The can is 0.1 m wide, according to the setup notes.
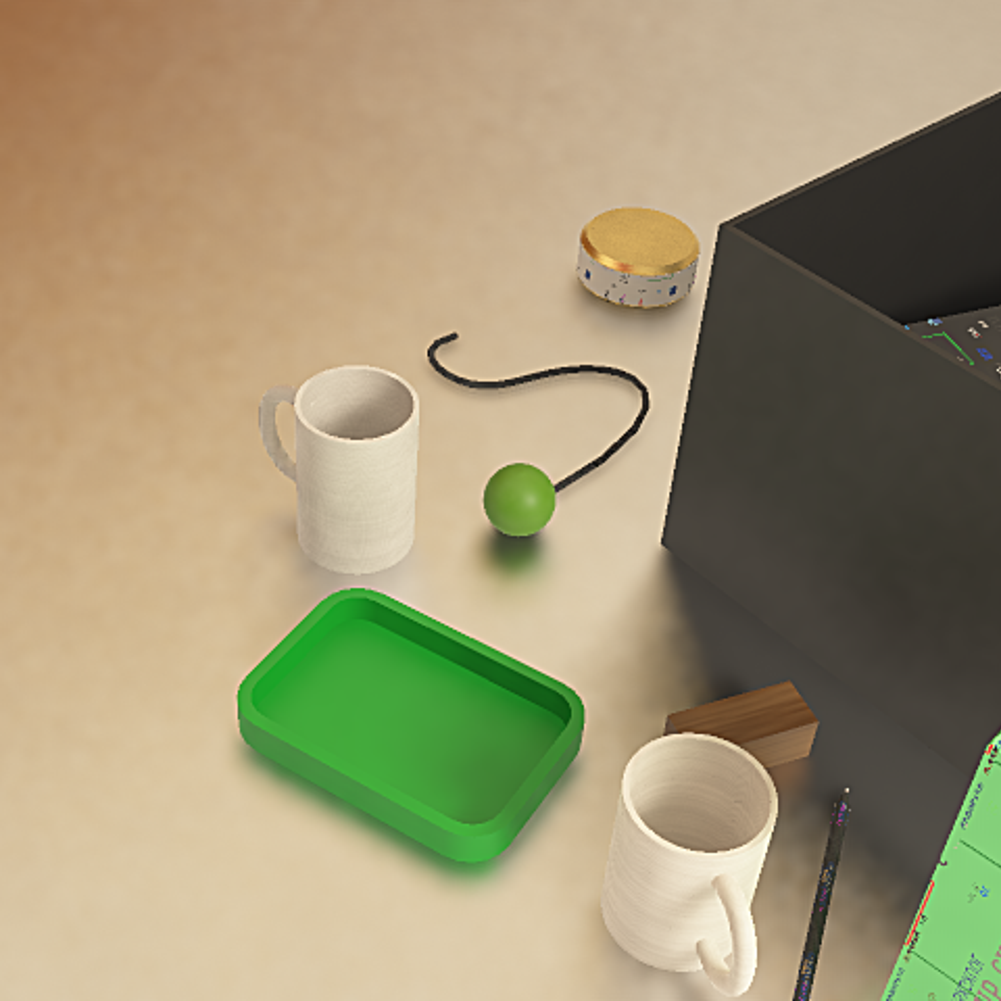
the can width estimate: 0.1 m
